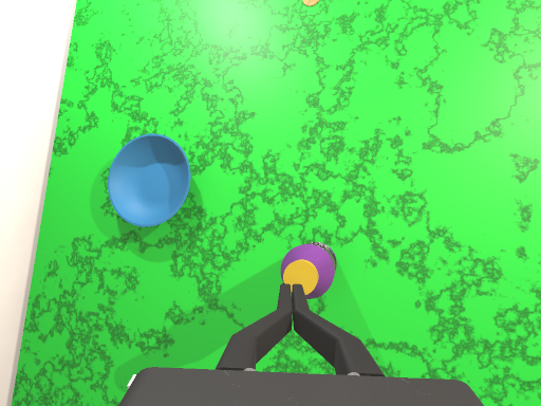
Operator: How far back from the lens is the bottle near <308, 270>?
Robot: It's roughly 267mm from the lens.
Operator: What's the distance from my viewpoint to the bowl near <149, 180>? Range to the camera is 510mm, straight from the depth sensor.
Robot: Depth: 510mm.
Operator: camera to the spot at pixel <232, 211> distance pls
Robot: It's 474mm away.
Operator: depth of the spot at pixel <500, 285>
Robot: The depth is 381mm.
